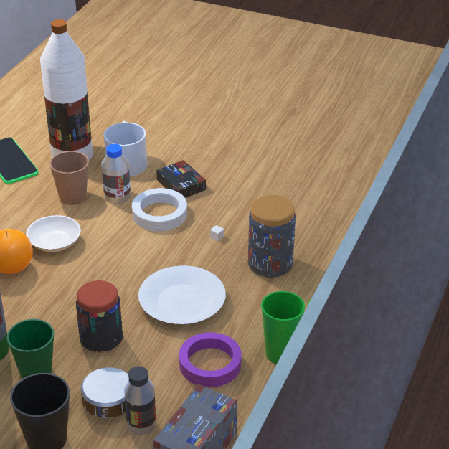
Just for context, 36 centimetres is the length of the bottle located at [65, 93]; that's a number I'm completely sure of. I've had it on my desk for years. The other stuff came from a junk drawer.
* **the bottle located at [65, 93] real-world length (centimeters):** 36
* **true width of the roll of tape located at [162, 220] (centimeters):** 14
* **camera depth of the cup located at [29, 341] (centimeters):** 227
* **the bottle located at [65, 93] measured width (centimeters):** 11
